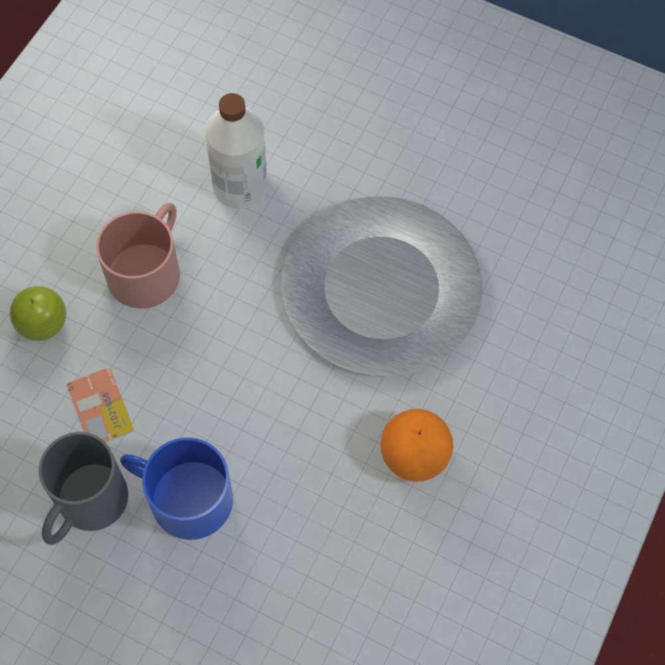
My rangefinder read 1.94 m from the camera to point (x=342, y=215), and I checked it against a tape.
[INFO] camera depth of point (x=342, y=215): 1.94 m
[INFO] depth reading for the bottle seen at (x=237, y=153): 1.82 m
